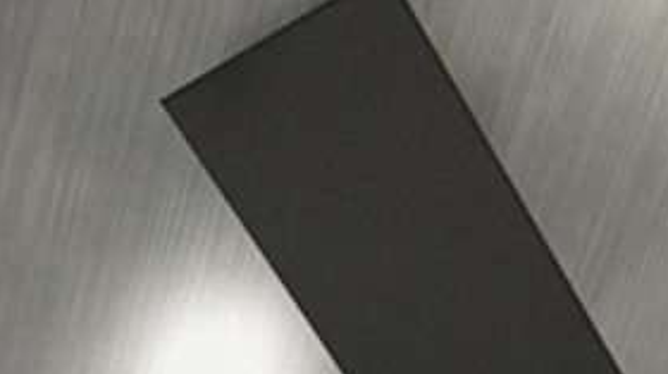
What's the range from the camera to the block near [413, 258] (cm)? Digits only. 16.4
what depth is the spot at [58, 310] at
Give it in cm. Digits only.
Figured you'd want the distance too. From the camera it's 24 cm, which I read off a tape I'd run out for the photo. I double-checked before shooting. 24
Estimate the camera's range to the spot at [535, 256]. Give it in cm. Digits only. 16.1
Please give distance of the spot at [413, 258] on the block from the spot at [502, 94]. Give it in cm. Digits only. 7.5
